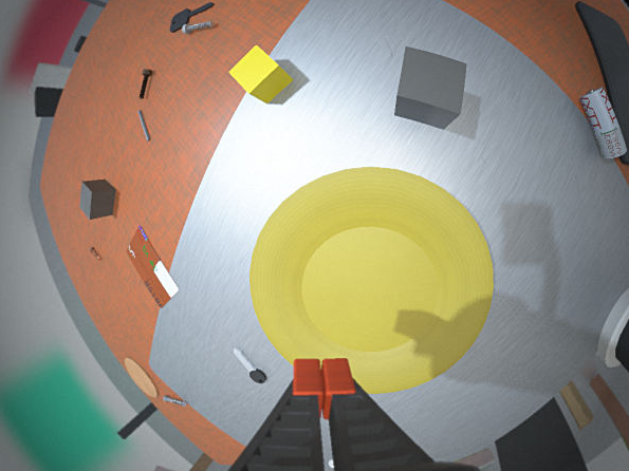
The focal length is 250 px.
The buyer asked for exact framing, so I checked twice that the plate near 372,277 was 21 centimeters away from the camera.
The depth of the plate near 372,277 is 21 centimeters.
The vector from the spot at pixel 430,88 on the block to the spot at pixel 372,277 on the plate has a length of 15.6 centimeters.
